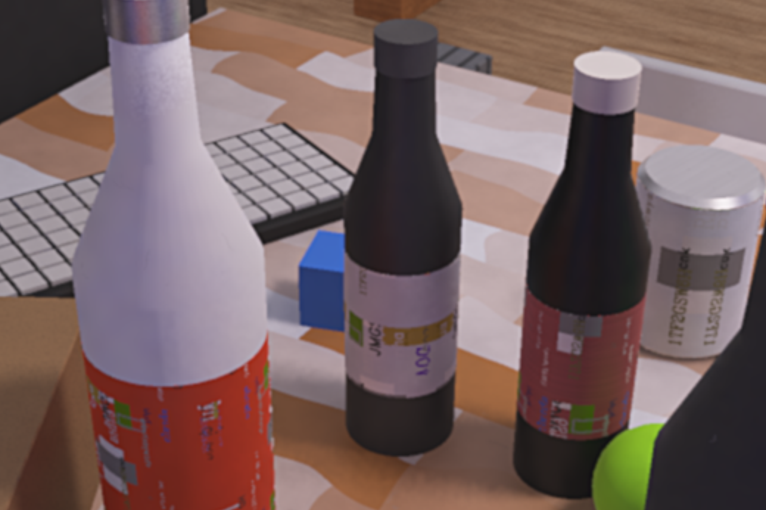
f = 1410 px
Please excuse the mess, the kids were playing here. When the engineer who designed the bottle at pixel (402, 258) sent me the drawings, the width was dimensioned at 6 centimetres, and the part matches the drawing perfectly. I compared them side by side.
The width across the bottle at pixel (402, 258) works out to 6 centimetres.
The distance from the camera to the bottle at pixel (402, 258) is 72 centimetres.
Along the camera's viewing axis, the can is 83 centimetres out.
